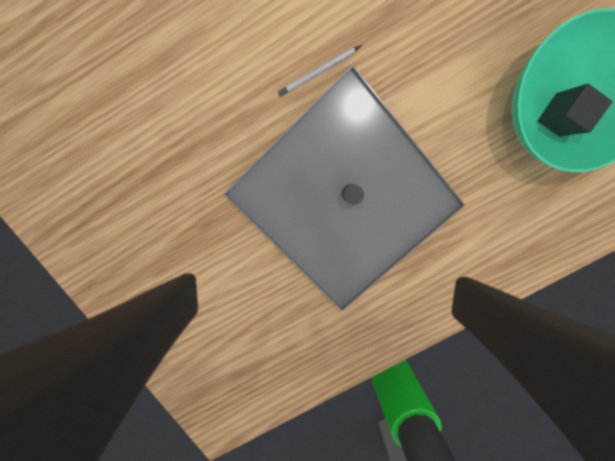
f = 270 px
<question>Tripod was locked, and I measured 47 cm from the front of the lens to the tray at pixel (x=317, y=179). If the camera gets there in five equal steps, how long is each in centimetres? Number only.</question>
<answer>9.4</answer>
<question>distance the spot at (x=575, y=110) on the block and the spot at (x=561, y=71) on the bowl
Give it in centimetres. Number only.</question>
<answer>9</answer>
